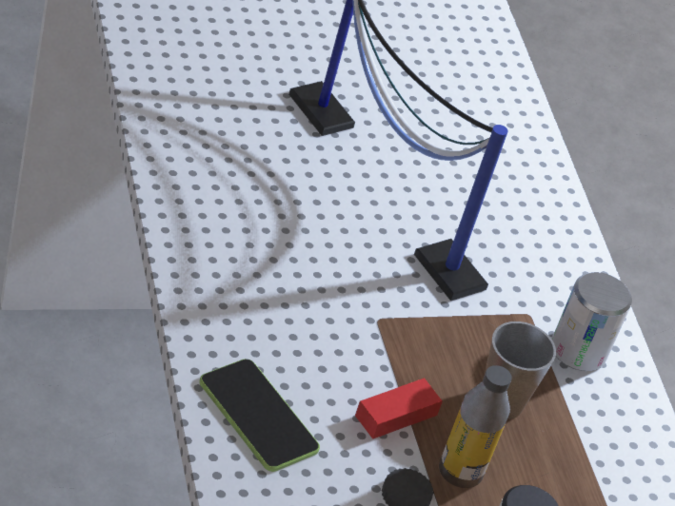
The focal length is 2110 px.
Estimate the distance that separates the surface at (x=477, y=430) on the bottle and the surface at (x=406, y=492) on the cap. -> 0.11m
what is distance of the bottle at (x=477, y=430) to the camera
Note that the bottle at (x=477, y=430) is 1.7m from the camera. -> 1.7m
